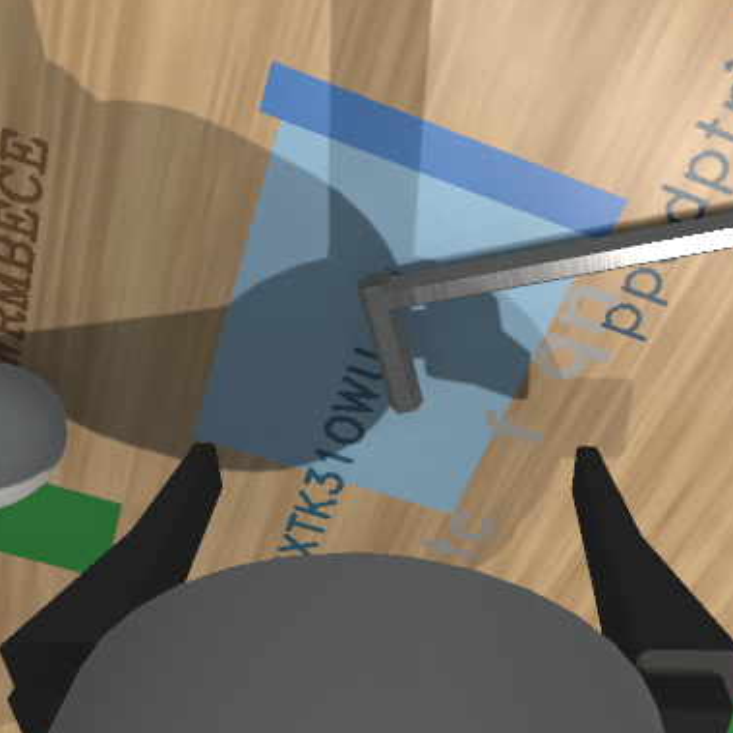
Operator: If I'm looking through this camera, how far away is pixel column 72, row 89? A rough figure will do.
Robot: approximately 15 cm
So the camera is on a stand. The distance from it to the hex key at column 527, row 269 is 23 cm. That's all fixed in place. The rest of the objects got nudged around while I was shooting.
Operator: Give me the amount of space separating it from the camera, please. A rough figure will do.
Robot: 23 cm
